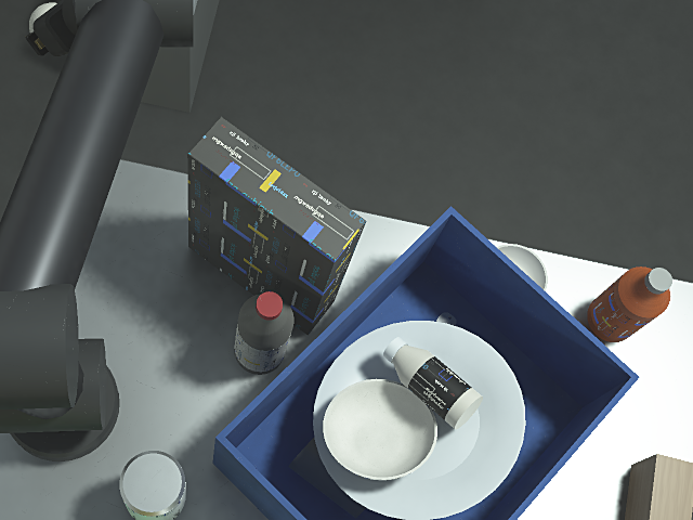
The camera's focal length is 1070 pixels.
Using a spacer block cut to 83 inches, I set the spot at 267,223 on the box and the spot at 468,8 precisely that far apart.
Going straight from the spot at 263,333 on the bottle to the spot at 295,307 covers 5.8 inches.
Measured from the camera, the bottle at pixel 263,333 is 62 inches away.
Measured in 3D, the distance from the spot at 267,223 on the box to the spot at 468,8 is 83 inches.
